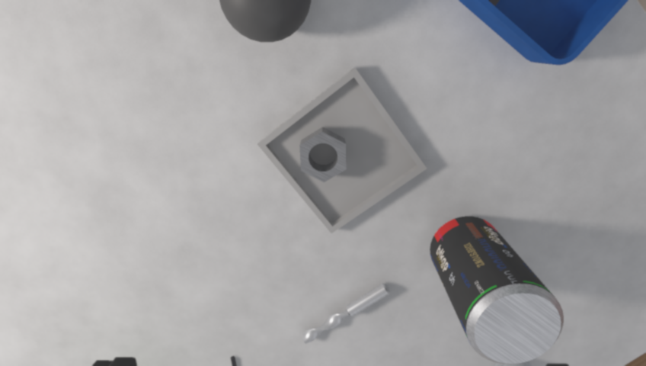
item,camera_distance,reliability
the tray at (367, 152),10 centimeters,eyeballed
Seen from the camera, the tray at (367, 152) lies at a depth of 36 centimeters.
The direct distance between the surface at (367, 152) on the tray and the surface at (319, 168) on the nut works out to 5 centimeters.
